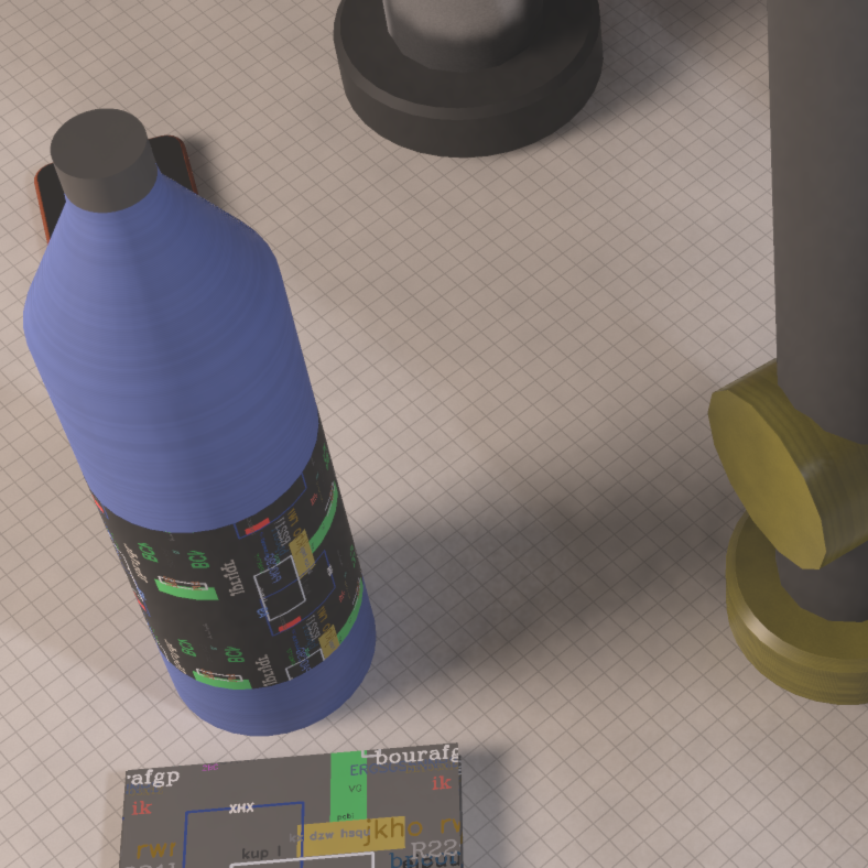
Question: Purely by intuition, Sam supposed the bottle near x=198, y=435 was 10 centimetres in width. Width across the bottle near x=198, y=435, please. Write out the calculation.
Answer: Distance from the camera ≈ 79.4 cm
Endpoints: (80, 468), (307, 371)
Size in pixels = sqrt((307 - 80)^2 + (468 - 371)^2) = 247 px
Focal length ≈ 2250 px
True size = distance from the camera * size in pixels / focal length = 79.4 * 247 / 2250 = 8.7 cm
